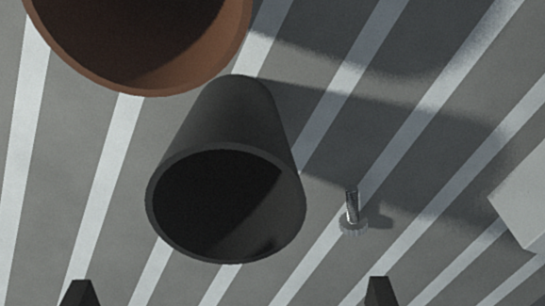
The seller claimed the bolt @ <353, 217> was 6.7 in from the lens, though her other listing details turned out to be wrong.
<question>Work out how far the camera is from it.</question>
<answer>10.6 in</answer>
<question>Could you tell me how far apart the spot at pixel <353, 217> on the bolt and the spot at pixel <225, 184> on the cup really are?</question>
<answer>3.7 in</answer>
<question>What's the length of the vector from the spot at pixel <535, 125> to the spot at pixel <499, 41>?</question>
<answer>2.5 in</answer>
